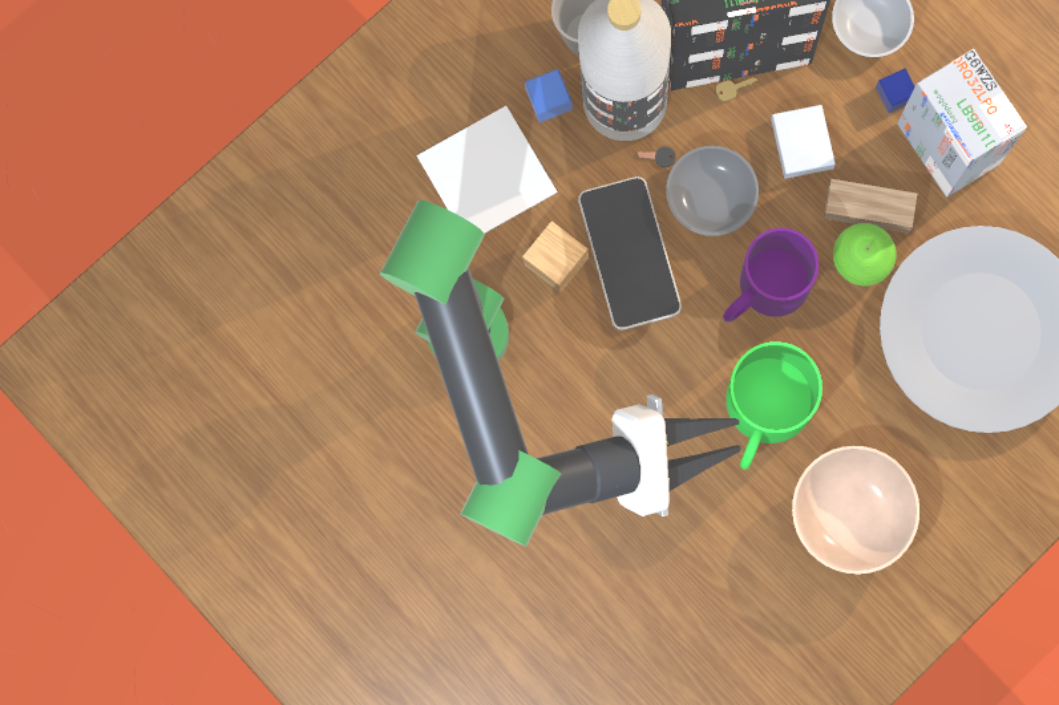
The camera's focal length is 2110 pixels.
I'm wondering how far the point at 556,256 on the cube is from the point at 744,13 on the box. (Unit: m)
0.32 metres
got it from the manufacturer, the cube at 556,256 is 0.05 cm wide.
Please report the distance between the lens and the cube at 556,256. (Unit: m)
2.12 metres
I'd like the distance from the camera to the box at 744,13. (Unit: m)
2 metres
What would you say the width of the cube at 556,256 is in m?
It looks closer to 0.05 metres, so I'd double-check that 0.05 cm.
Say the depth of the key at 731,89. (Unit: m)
2.21 metres
